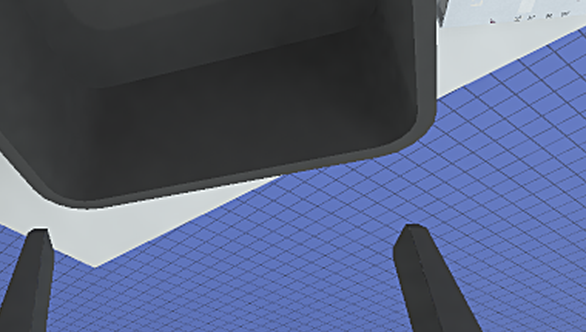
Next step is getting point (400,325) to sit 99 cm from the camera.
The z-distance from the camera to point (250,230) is 38.2 cm.
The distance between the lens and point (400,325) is 51.6 cm.
